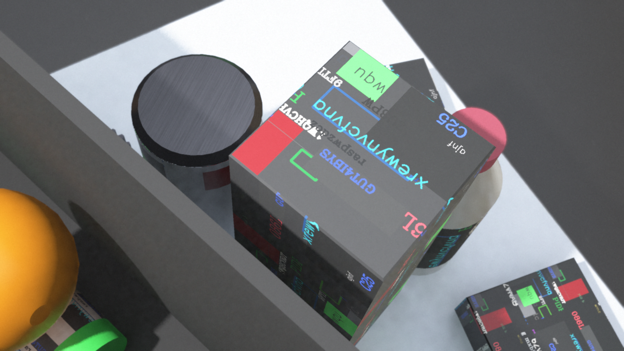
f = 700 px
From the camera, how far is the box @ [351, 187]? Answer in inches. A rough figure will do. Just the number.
10
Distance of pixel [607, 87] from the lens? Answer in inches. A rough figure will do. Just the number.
59
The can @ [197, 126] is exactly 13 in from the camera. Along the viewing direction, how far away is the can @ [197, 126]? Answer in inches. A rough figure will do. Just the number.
13
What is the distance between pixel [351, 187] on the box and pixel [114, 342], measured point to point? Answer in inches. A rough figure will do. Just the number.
7
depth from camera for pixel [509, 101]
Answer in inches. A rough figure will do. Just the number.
55
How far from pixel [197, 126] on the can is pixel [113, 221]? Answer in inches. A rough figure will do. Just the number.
2
